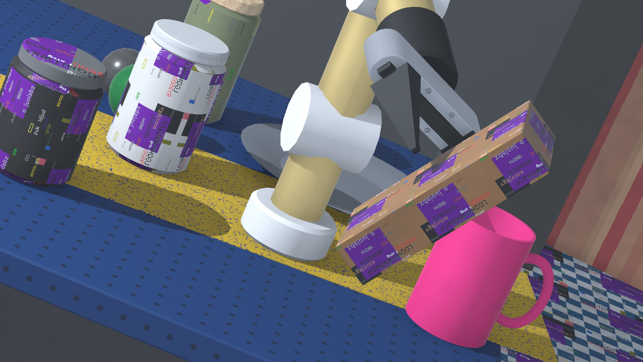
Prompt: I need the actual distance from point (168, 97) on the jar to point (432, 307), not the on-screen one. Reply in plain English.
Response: They're about 0.33 m apart.

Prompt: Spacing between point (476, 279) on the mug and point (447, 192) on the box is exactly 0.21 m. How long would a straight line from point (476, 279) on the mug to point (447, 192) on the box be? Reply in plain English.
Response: No need to estimate: it's 0.21 m.

